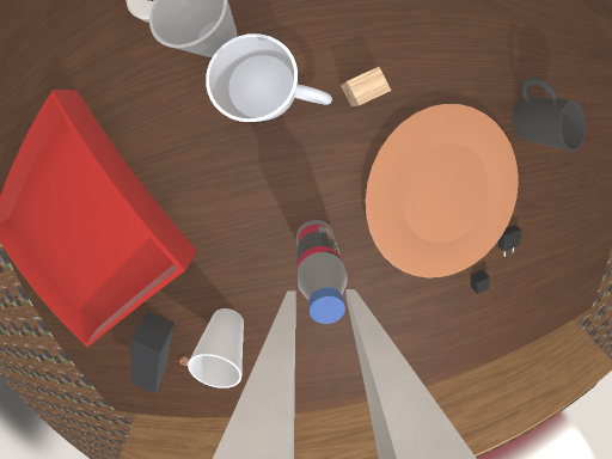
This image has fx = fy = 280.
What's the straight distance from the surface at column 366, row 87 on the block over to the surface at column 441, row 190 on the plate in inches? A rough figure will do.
around 7 inches
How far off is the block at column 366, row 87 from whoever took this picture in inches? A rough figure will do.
around 10 inches
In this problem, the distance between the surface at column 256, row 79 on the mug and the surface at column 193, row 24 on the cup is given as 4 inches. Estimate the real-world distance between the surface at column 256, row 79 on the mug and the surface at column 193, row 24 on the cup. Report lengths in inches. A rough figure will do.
4 inches
